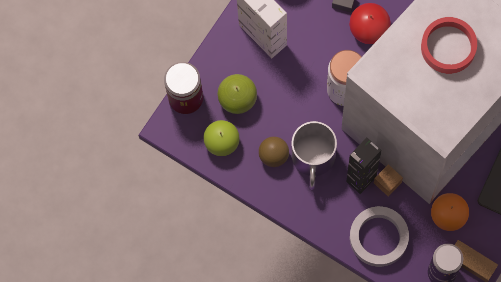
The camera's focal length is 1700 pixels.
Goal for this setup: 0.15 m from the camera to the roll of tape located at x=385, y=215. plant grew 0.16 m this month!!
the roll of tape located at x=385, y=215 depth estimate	3.1 m
